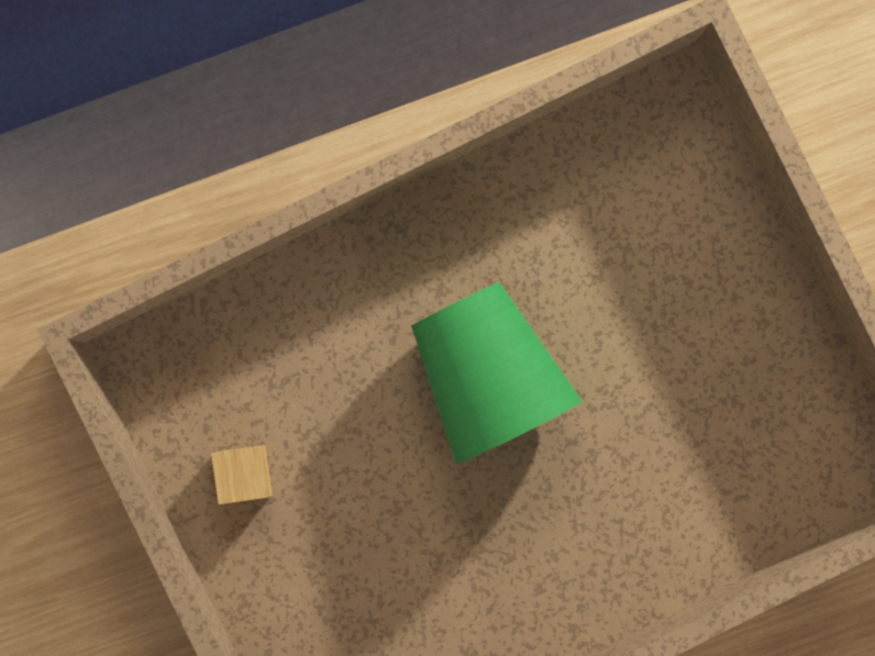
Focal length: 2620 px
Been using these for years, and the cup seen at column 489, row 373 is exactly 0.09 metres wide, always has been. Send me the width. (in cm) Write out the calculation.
True size ≈ 9.0 cm, as given
No estimate is needed, so the answer is 9.0 cm.
